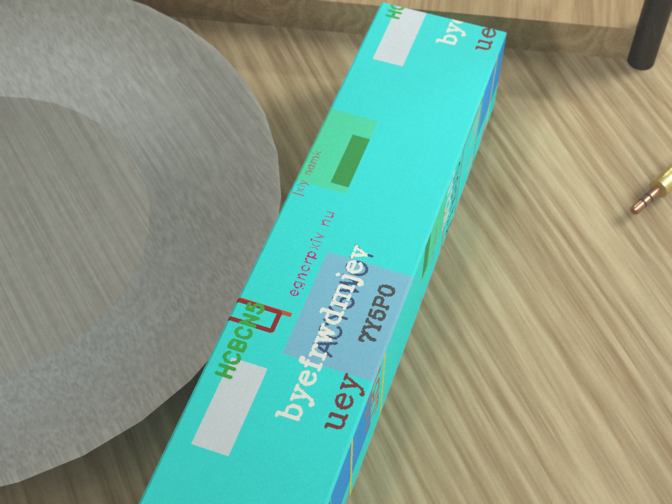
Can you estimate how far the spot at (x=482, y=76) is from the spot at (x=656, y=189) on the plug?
Approximately 73 mm.
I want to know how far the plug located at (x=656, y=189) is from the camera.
Close to 377 mm.
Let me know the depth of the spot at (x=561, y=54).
423 mm.
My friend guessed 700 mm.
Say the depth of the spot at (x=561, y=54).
Estimated at 423 mm.
